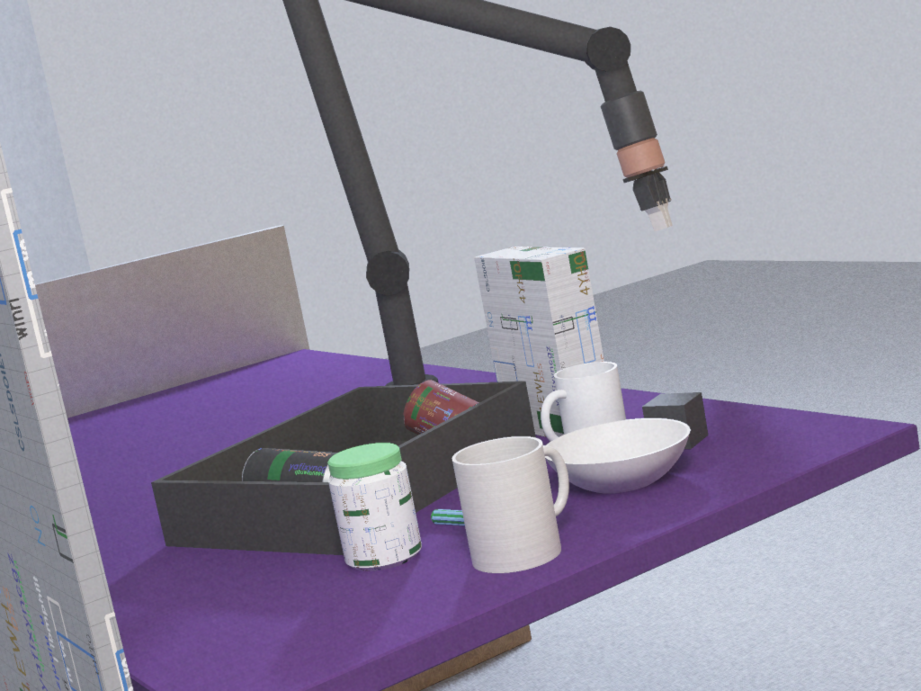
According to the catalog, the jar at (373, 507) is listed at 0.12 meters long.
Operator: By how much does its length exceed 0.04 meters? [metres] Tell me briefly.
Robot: That comes to 0.08 meters.
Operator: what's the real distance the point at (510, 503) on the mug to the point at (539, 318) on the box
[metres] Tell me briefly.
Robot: I get 0.43 meters.
